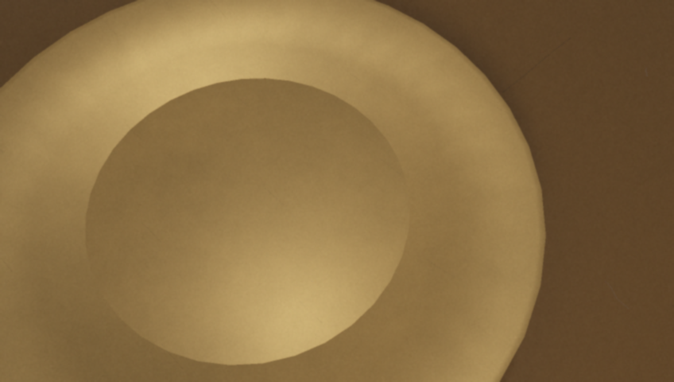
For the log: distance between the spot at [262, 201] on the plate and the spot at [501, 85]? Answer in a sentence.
Going straight from the spot at [262, 201] on the plate to the spot at [501, 85] covers 5.9 inches.
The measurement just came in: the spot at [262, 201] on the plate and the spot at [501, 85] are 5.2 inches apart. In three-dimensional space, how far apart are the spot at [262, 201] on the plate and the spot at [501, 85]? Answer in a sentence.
Measured point to point, the spot at [262, 201] on the plate and the spot at [501, 85] are 5.2 inches apart.
